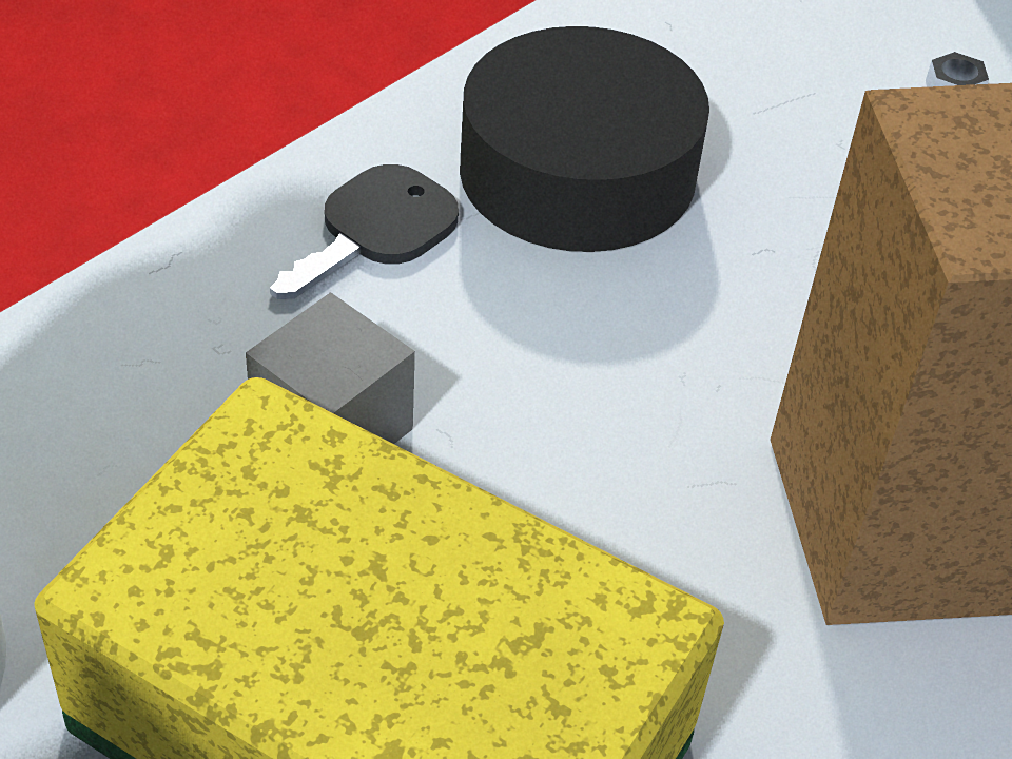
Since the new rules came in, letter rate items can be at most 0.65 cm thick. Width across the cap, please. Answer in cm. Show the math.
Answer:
Distance from the camera ≈ 38.1 cm
Opposite edges: (462, 125), (701, 152)
Apparent span = sqrt((701 - 462)^2 + (152 - 125)^2) = 241 px
Focal length ≈ 1670 px
True span = distance from the camera * apparent span / focal length = 38.1 * 241 / 1670 = 5.5 cm
